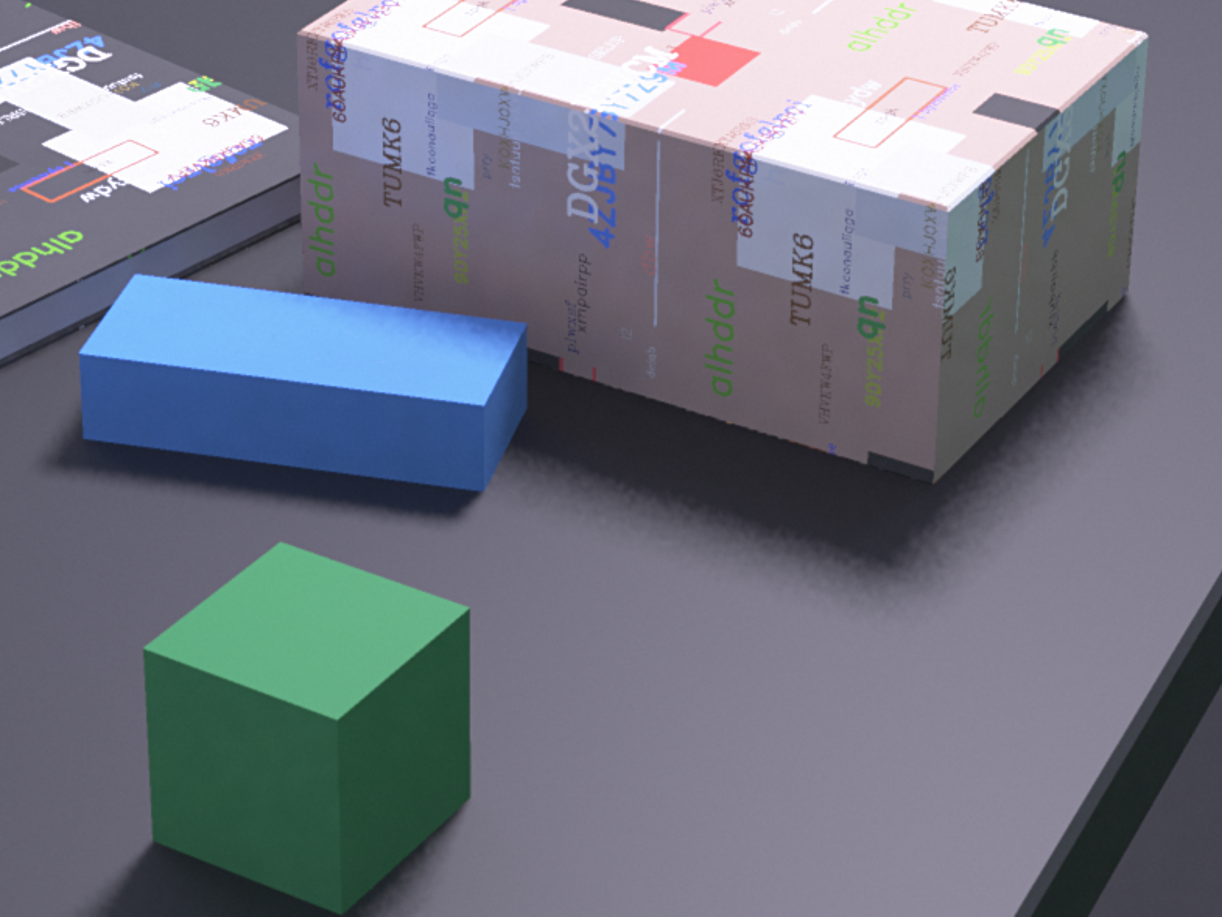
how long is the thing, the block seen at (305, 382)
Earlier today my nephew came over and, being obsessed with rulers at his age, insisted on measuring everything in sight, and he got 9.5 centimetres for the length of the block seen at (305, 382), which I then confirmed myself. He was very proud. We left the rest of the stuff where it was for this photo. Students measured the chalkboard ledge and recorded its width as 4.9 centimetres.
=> 9.5 centimetres end to end.
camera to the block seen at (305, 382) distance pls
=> It's 86.7 centimetres away.
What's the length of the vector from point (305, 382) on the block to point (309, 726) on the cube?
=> It comes to 15.2 centimetres.
